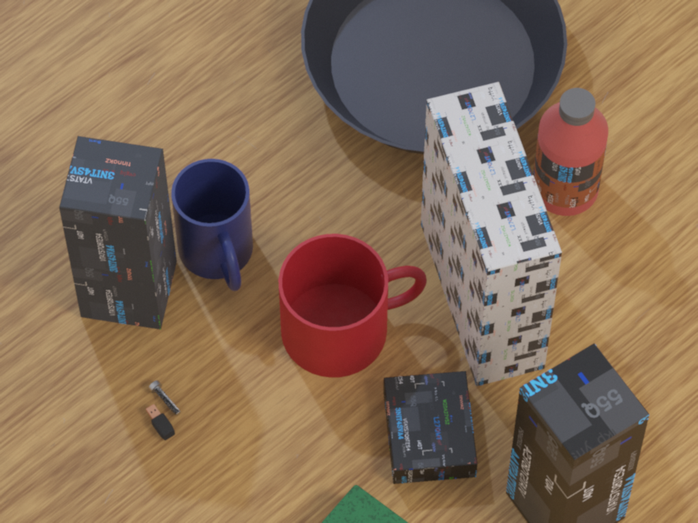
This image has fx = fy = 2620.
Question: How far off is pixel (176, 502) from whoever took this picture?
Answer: 2.2 m

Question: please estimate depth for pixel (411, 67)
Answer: 2.4 m

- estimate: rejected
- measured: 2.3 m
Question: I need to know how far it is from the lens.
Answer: 2.3 m

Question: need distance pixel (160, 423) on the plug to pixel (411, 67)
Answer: 0.4 m

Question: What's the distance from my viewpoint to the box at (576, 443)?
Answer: 1.92 m

